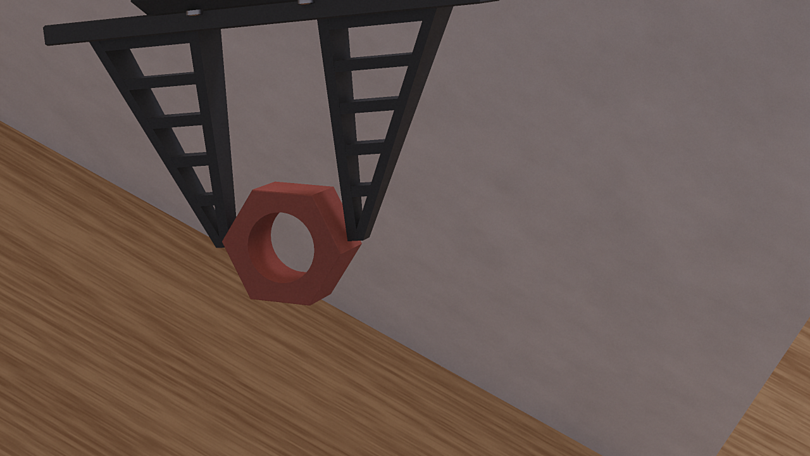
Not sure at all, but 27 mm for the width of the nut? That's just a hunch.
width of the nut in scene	35 mm
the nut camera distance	499 mm
